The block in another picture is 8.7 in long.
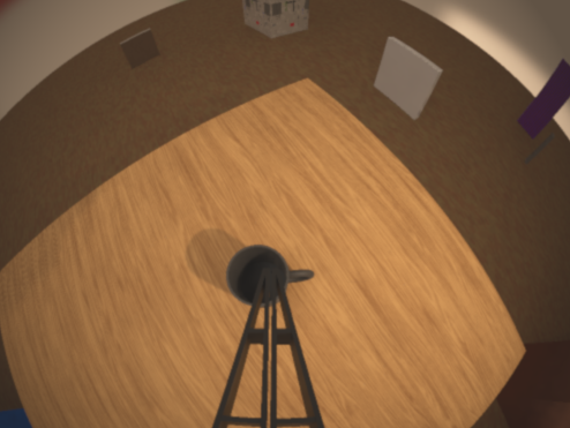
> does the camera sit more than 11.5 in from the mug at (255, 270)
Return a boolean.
True
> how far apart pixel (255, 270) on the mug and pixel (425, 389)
About 14.8 in.
